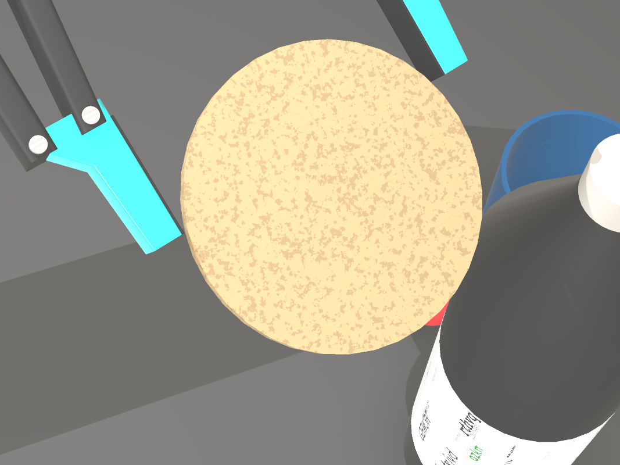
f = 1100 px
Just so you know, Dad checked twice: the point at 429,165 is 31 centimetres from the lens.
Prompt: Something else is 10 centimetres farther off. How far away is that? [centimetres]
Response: 41

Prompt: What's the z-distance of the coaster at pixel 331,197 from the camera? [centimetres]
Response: 30

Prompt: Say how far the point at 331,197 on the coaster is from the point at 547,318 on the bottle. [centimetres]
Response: 13.9

